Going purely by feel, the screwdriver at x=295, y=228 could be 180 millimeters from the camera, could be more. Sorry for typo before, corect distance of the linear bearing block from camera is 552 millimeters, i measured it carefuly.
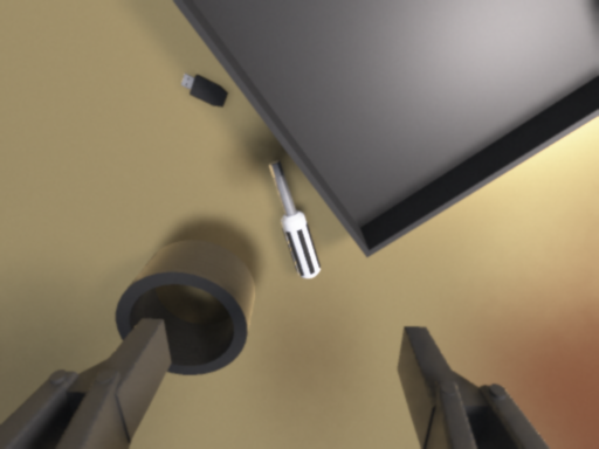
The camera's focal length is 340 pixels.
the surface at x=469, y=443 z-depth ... 88 millimeters.
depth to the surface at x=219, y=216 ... 264 millimeters.
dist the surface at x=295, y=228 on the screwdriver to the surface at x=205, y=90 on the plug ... 111 millimeters.
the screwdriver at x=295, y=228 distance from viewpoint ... 248 millimeters.
